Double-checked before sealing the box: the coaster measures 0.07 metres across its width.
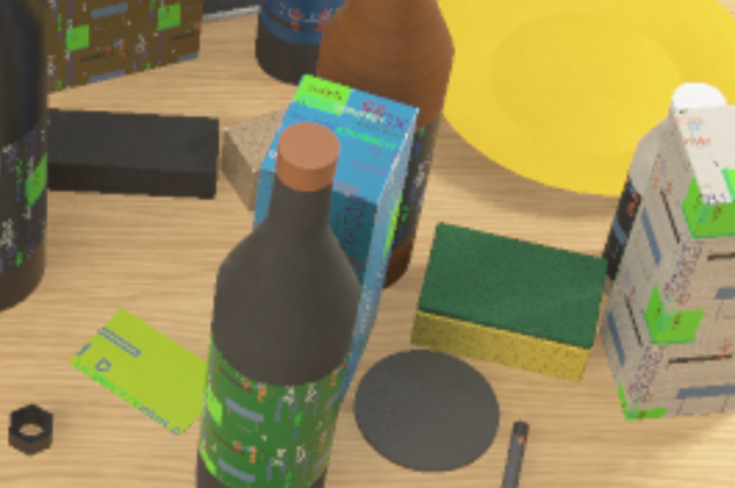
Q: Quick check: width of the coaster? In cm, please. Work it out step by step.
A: Physical span ~ 7.0 cm (your figure)
There's nothing to calculate: the width is 7.0 cm.
